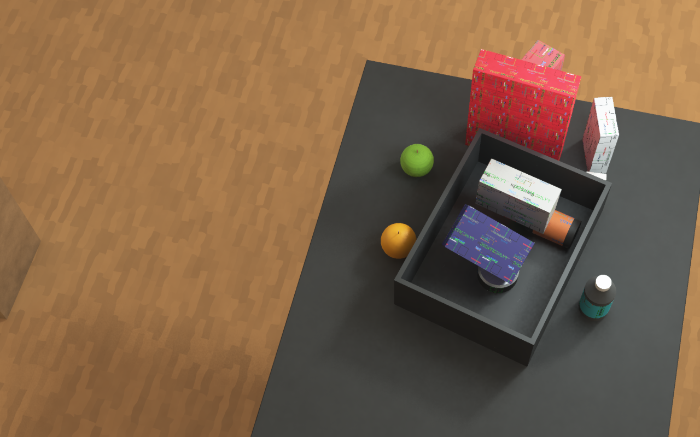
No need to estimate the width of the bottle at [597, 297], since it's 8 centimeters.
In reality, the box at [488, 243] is 13 centimeters wide.
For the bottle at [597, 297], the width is 8 centimeters.
